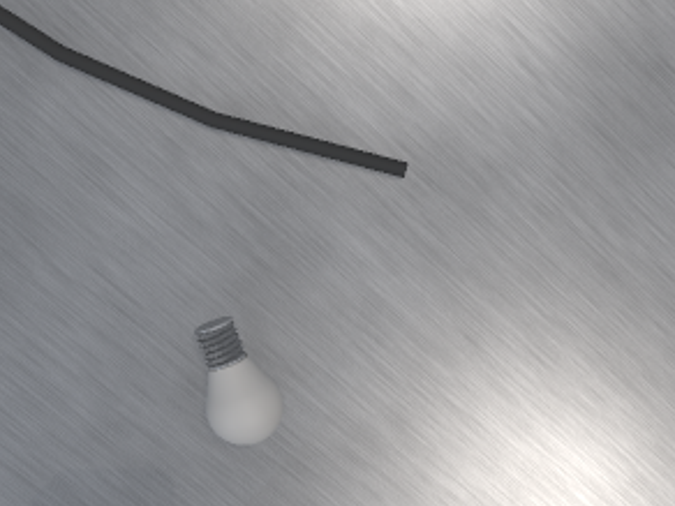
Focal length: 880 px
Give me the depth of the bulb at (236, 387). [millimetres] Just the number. 242
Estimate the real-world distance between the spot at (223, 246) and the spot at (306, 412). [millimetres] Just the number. 56
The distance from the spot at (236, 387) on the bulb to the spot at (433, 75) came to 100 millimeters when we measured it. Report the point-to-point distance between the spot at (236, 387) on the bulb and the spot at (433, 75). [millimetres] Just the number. 100
